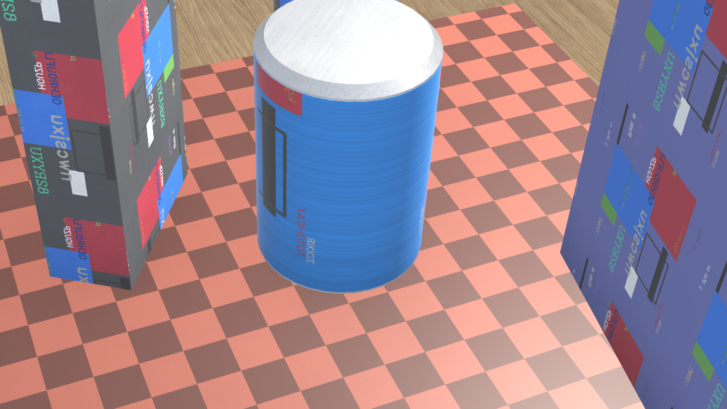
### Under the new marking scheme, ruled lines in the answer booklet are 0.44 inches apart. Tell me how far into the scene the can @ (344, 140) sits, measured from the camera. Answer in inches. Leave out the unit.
16

